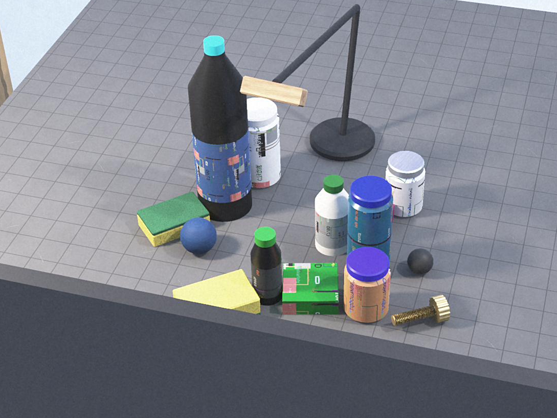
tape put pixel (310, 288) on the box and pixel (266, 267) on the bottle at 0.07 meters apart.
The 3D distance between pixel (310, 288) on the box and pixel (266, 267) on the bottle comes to 0.07 meters.
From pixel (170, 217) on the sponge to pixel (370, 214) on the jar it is 0.3 meters.
